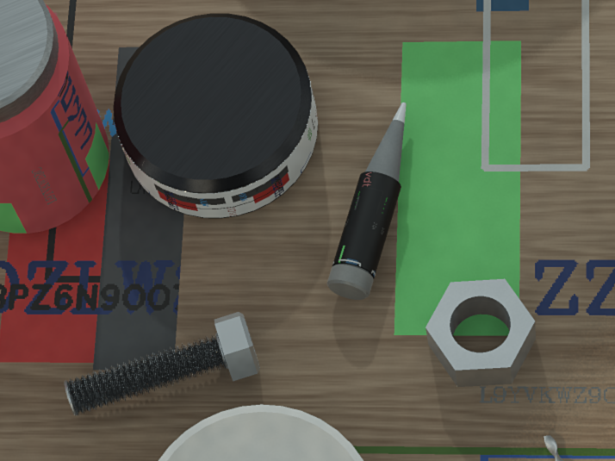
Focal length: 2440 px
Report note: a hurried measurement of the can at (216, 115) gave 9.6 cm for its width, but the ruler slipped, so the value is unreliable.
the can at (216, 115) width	8.4 cm
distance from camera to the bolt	100.2 cm
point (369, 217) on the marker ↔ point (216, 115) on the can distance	7.8 cm
